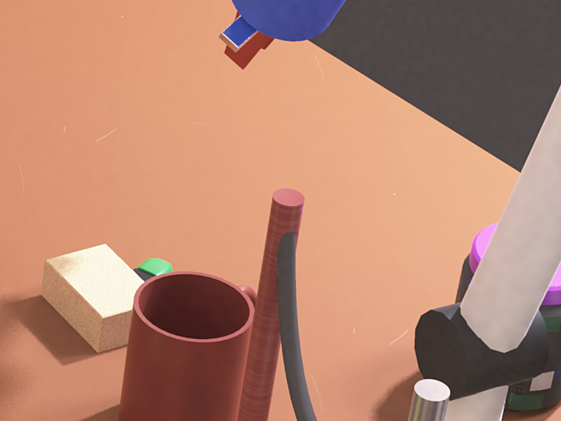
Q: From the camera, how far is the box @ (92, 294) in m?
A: Approximately 1.81 m.
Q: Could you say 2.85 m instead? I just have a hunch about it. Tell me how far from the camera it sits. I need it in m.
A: I'd say 1.81 m.
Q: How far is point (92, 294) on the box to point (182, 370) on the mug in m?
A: Just about 0.15 m.
